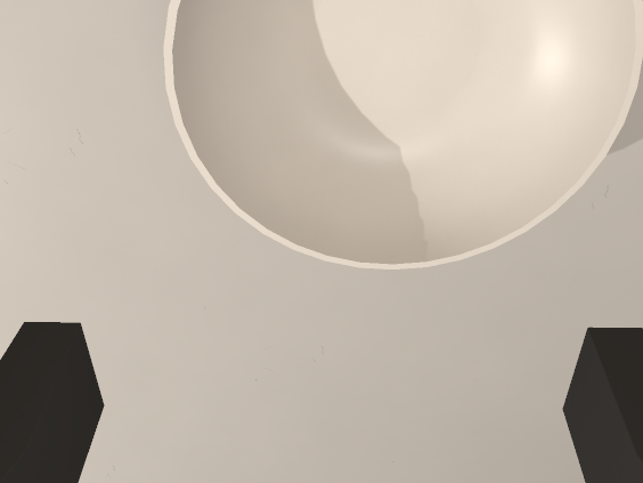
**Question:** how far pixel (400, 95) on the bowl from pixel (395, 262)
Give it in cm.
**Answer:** 7 cm

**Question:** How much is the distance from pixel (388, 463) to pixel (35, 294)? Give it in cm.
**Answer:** 23.7 cm

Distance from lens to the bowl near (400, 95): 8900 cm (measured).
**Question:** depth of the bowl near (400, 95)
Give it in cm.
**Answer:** I think there's been a mix-up: it looks like 29.6 cm, not 8900 cm.

